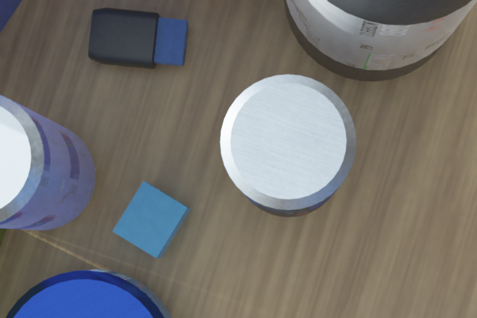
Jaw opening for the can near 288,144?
approximately 2.1 inches

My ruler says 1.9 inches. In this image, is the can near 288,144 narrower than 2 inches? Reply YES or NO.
YES

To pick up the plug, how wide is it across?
approximately 1 inch

